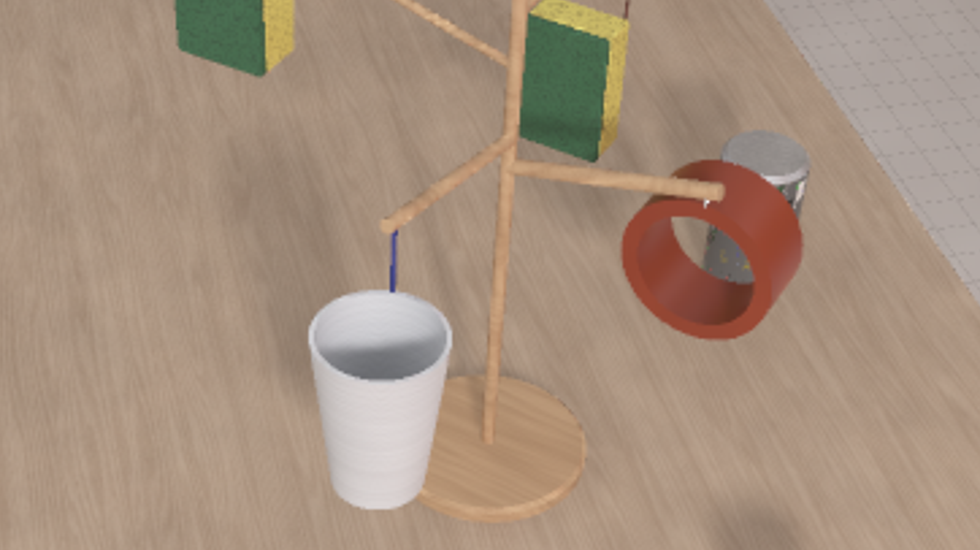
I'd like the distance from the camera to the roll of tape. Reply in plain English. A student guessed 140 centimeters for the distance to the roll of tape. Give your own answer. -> Around 114.8 centimeters.
